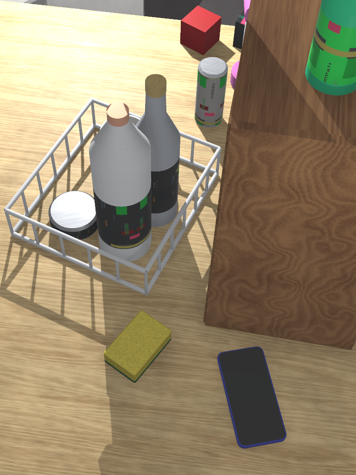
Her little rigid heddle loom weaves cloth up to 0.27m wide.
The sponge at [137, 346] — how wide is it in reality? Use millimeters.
65 mm
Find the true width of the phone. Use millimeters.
72 mm
